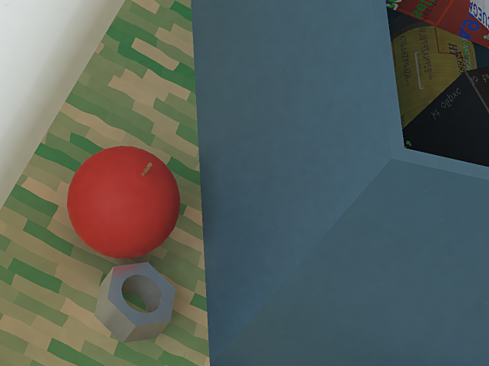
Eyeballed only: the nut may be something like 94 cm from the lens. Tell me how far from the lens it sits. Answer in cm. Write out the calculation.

Actual size: about 4.3 cm
Endpoints: (107, 275), (163, 329)
Size in pixels = sqrt((163 - 107)^2 + (329 - 275)^2) = 78 px
Focal length: about 1910 px
Depth = focal length * actual size / size in pixels = 1910 * 4.3 / 78 = 105.3 cm
